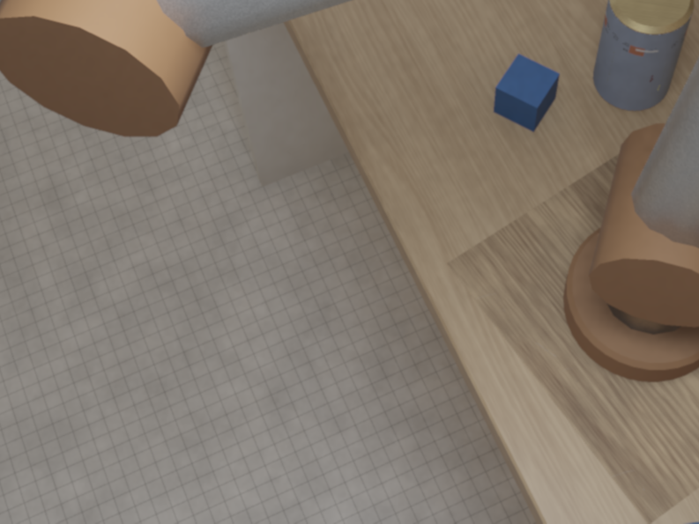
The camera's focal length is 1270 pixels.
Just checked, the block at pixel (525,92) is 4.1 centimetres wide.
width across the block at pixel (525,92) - 4.1 centimetres
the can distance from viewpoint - 88.6 centimetres
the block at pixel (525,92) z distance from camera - 94.3 centimetres
